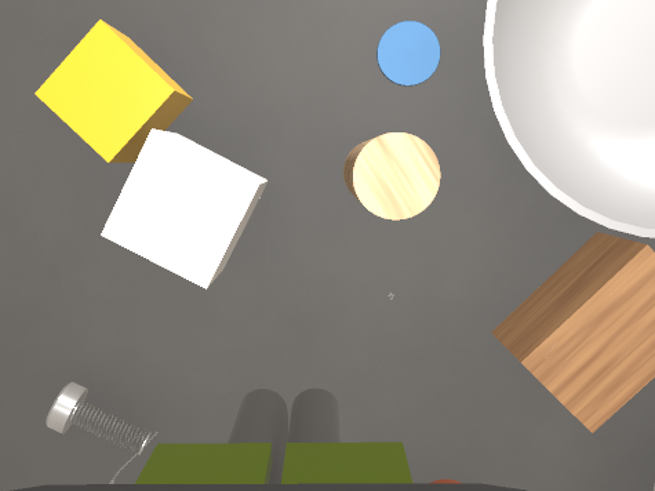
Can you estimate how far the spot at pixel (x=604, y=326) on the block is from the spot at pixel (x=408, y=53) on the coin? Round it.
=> 12 cm
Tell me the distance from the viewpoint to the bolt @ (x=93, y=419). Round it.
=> 25 cm
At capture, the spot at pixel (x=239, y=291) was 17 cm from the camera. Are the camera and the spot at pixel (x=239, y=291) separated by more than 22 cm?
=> no
